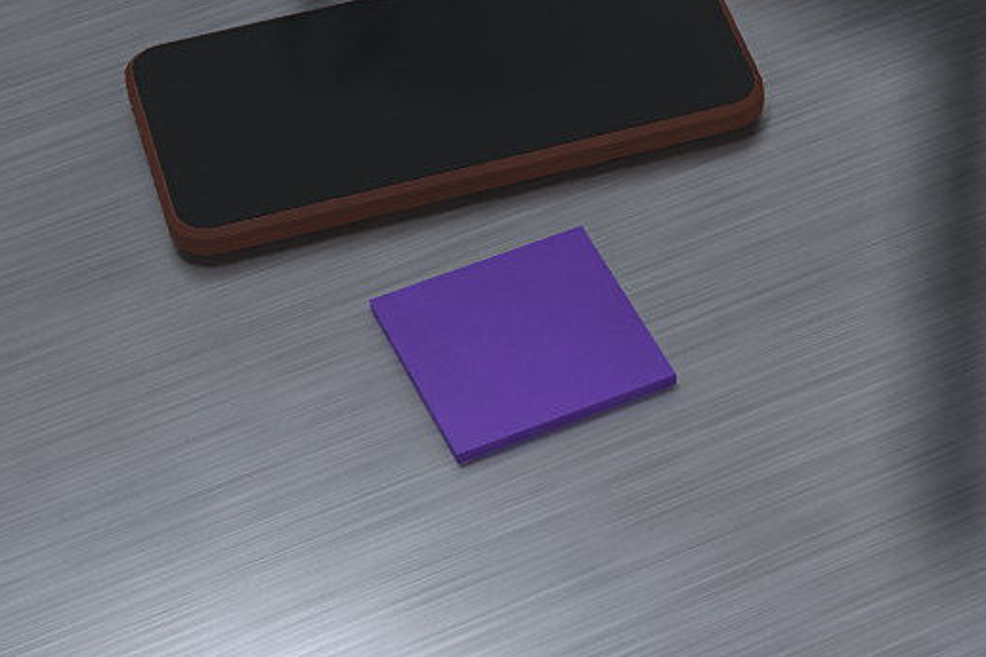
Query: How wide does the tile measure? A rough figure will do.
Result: I'd put it at 2 in.
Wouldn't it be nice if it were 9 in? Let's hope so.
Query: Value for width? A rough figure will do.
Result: I'd put it at 2 in.
